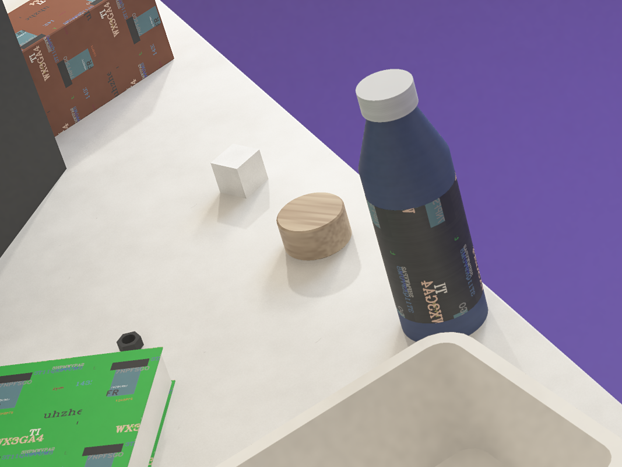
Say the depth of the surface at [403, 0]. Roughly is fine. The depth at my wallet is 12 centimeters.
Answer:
273 centimeters
